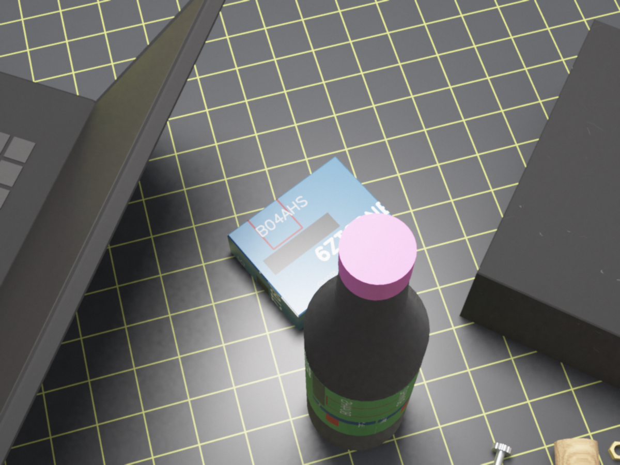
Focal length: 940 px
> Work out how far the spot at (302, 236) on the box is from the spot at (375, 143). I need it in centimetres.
9.9
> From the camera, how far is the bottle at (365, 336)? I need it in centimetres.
40.8
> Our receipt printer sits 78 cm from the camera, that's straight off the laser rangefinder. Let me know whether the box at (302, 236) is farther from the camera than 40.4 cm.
yes
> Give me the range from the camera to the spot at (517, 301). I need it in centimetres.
53.7
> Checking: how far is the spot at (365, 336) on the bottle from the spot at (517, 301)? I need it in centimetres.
15.9
